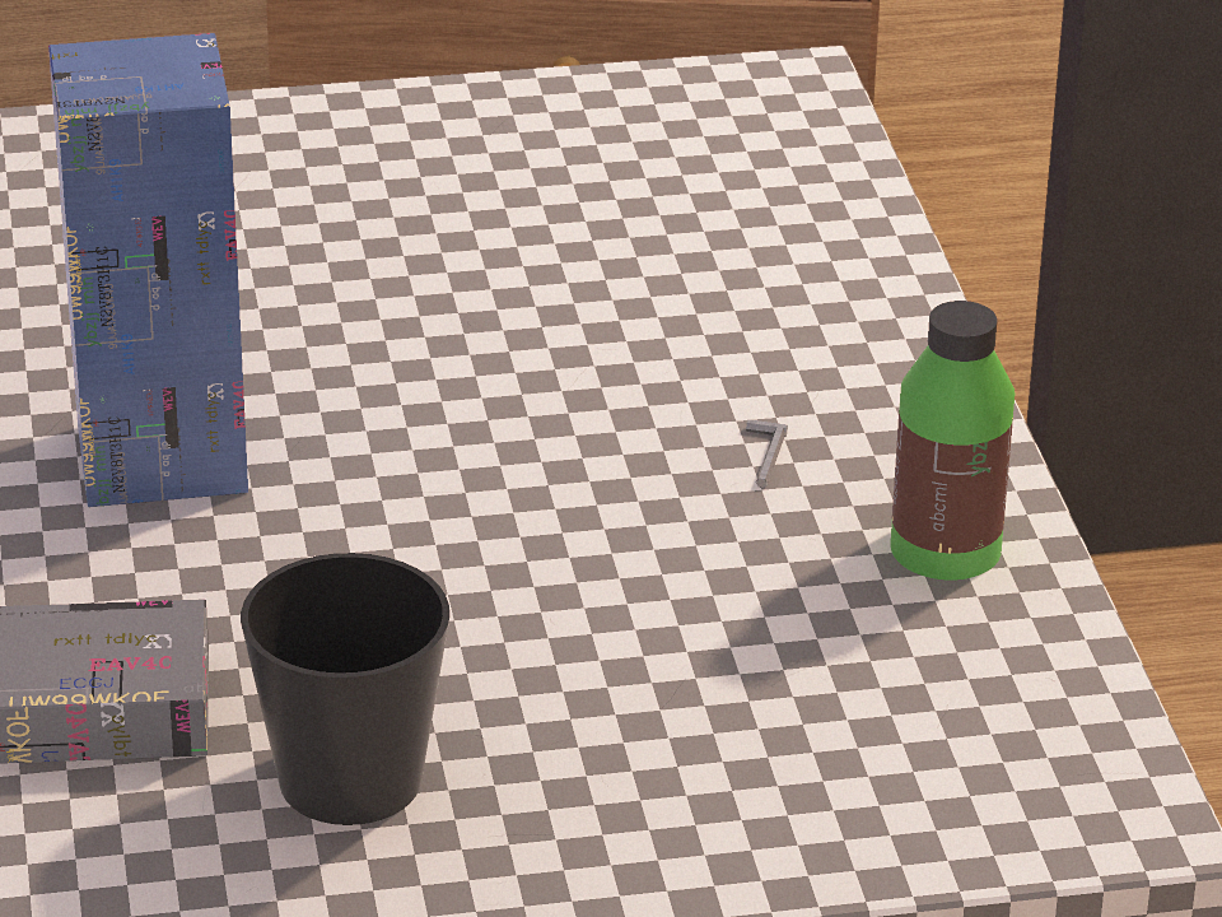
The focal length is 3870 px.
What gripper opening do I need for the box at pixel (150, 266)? 0.08 meters
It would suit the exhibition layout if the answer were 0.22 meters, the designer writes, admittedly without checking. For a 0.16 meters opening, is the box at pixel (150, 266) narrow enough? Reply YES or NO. YES
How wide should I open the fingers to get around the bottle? 0.05 meters
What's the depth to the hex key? 1.83 meters
